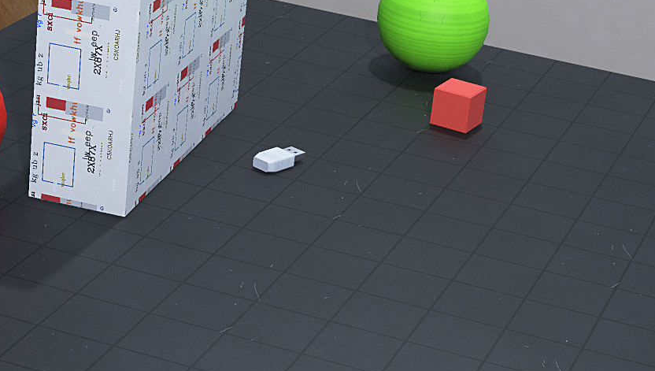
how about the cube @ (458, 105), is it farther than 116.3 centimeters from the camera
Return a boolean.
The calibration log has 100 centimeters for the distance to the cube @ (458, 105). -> False
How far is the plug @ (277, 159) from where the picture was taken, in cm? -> About 92.5 centimeters
